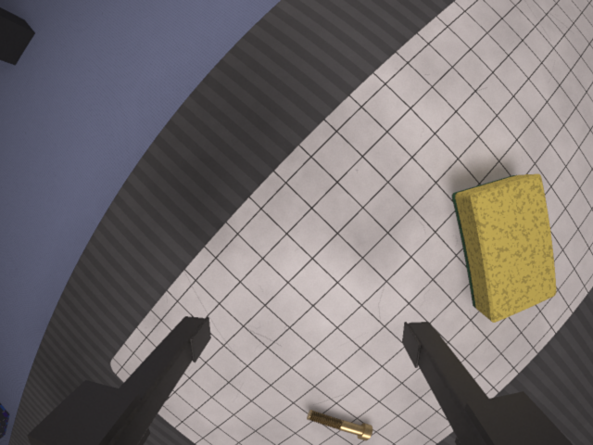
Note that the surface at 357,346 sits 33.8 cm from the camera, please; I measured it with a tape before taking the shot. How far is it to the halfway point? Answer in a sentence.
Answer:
Going by the figure you gave, it's 16.9 cm.
